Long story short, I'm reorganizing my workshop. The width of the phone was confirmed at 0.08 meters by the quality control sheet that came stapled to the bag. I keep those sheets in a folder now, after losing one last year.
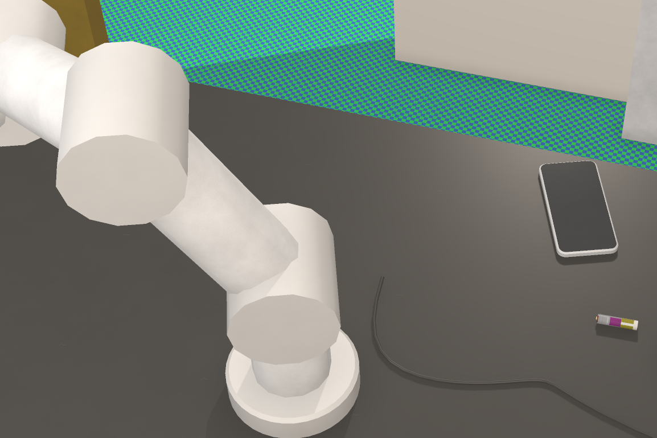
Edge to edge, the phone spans 0.08 meters.
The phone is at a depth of 1.73 meters.
